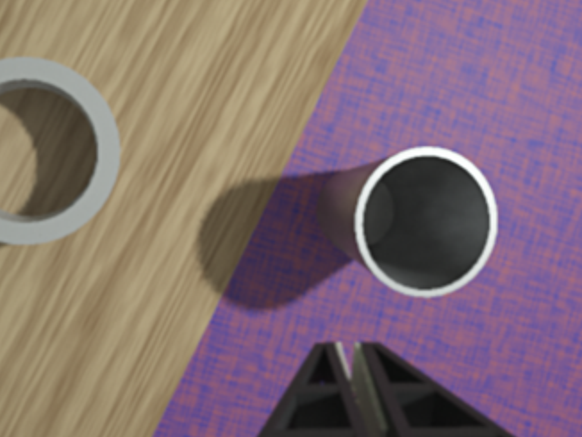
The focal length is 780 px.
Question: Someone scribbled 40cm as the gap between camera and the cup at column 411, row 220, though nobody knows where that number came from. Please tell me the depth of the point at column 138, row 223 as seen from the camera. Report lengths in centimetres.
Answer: 46.1

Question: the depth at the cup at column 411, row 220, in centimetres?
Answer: 48

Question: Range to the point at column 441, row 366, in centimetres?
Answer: 52.1

